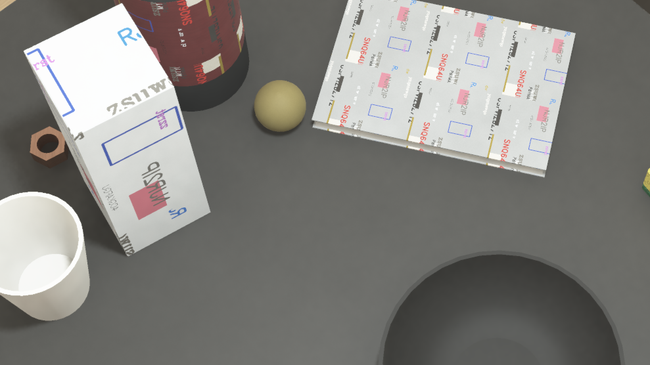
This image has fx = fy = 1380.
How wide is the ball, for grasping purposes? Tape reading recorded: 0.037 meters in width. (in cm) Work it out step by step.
True span ~ 3.7 cm (from the question)
There's nothing to calculate: the width is 3.7 cm.
